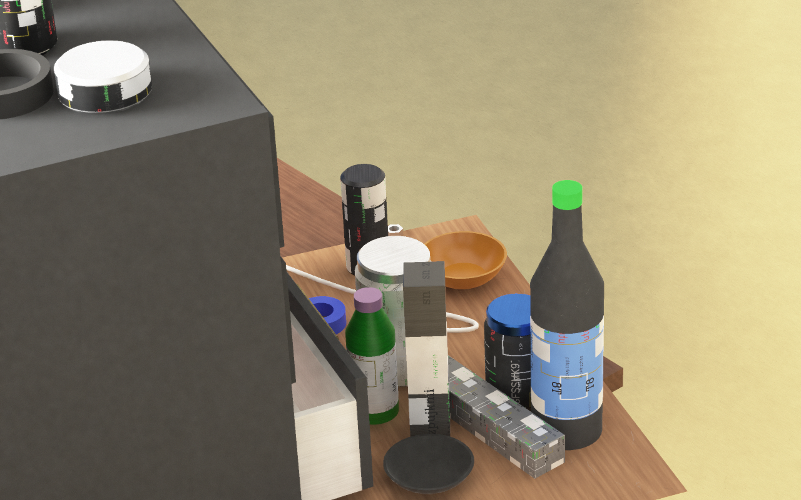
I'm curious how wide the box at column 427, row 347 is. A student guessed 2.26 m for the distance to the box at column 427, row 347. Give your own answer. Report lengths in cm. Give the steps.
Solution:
Distance ≈ 210.2 cm
Endpoints: (406, 350), (447, 348)
Apparent size = √((447 - 406)² + (350 - 348)²) = 41 px
Focal length ≈ 2030 px
True size = distance × apparent size / focal length = 210.2 × 41 / 2030 = 4.2 cm
